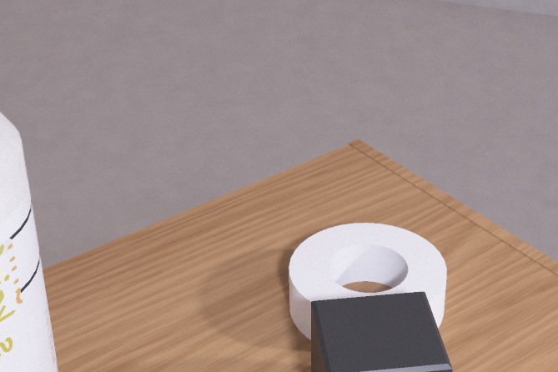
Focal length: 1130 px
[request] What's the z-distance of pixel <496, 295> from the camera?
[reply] 45.9 centimeters.
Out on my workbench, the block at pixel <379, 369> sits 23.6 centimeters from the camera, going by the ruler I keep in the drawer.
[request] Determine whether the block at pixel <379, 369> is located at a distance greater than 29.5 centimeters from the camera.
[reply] No.
